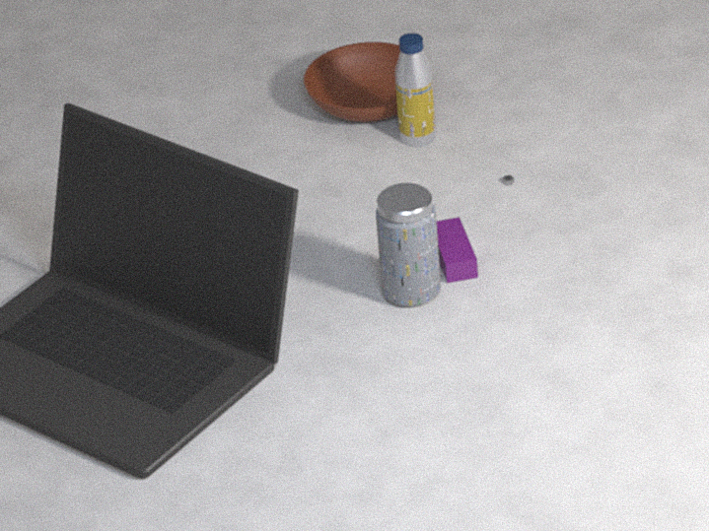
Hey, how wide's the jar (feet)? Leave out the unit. 0.2
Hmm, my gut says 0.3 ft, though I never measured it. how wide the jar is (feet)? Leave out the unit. 0.2
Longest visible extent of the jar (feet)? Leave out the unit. 0.5
